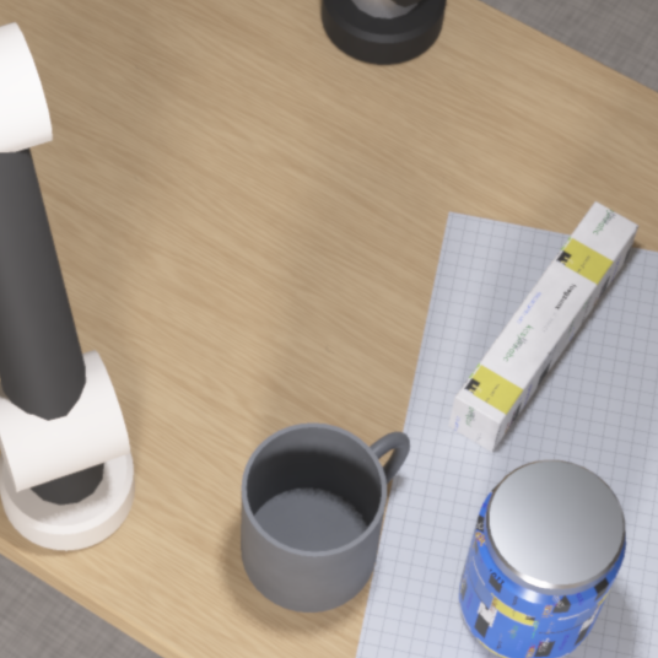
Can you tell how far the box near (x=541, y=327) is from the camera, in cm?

Relative to the camera, the box near (x=541, y=327) sits at a depth of 132.1 centimeters.

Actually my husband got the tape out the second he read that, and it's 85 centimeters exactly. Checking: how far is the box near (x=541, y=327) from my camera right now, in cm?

Seen from the camera, the box near (x=541, y=327) lies at a depth of 85 centimeters.

